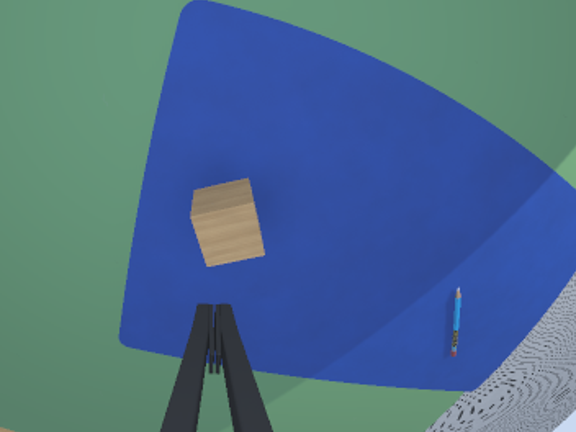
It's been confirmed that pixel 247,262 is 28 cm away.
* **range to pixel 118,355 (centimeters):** 31
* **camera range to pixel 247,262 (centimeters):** 28
